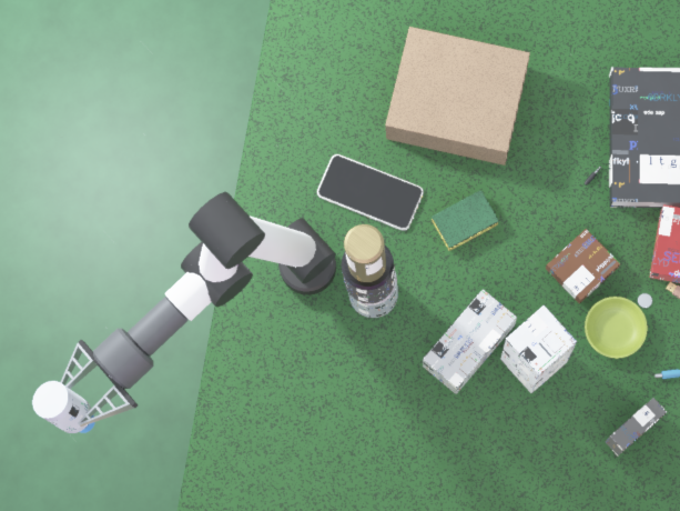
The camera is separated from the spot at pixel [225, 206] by 2.22 m.
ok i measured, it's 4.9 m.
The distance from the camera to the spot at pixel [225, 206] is 4.9 m.
